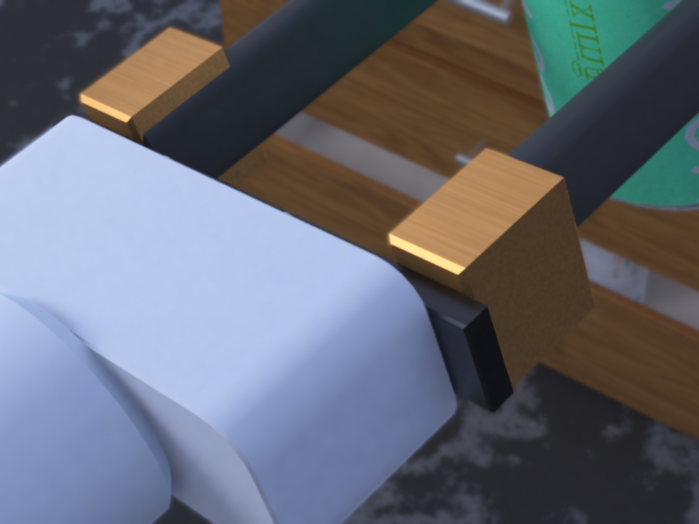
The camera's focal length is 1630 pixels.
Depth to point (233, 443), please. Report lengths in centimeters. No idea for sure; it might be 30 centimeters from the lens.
24.1 centimeters

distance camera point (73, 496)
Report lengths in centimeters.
25.6 centimeters

